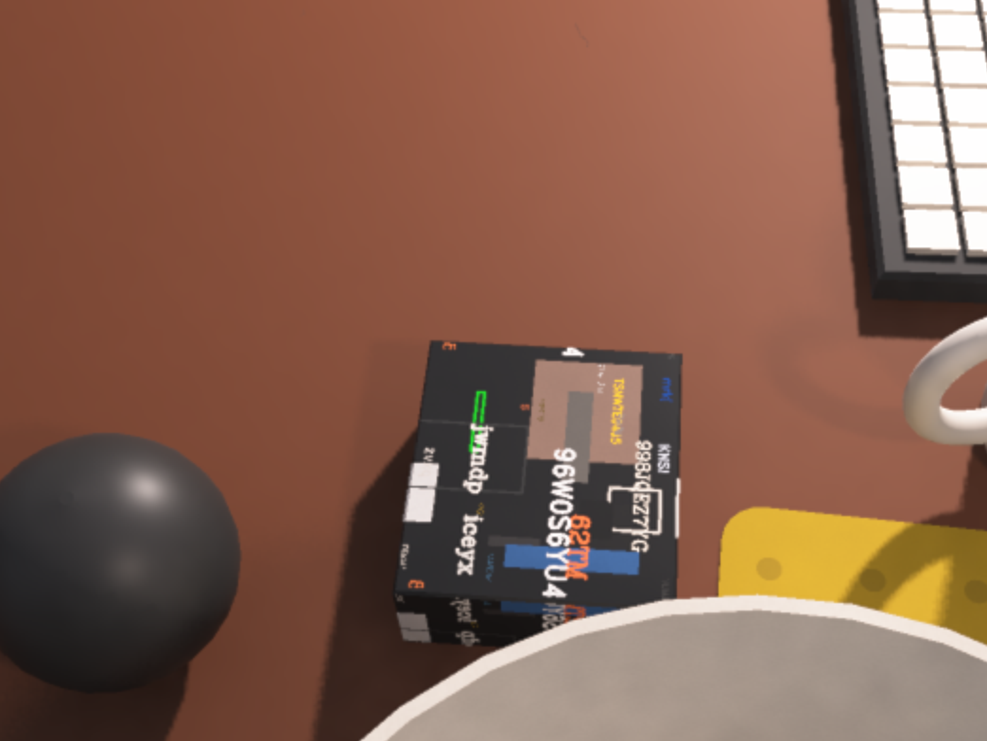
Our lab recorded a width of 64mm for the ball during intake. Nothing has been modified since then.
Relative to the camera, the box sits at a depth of 350mm.
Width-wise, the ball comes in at 64mm.
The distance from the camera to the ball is 305mm.
